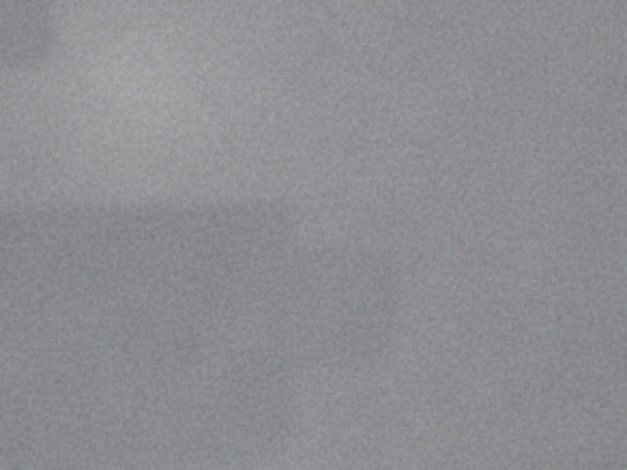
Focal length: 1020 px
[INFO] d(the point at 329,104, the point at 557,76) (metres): 0.06
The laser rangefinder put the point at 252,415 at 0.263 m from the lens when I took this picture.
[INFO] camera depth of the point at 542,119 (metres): 0.267
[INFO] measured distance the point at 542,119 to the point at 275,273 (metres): 0.079
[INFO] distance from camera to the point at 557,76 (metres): 0.265
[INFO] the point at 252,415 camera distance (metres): 0.263
